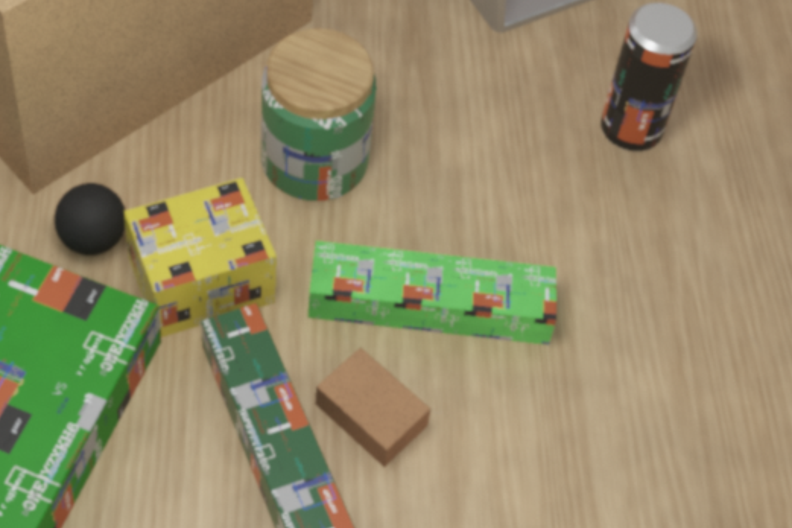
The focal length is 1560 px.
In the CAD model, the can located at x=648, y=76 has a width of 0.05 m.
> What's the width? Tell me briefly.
0.05 m wide.
